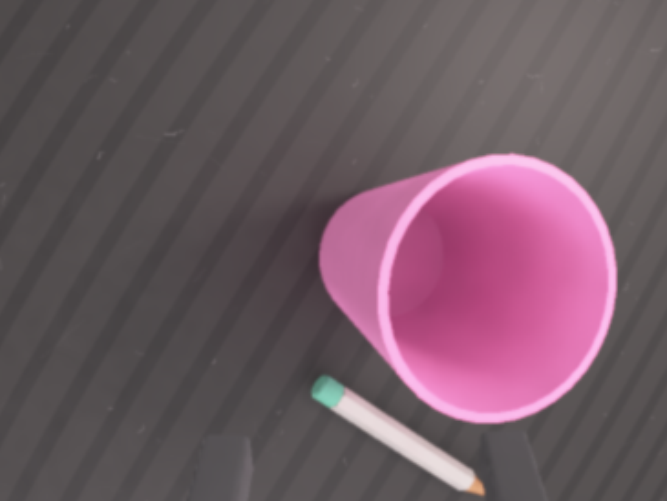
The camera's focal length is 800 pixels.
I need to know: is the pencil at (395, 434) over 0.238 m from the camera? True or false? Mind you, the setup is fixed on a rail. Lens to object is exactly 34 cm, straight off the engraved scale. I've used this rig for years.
True.
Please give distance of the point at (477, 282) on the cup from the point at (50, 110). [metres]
Straight line: 0.185 m.
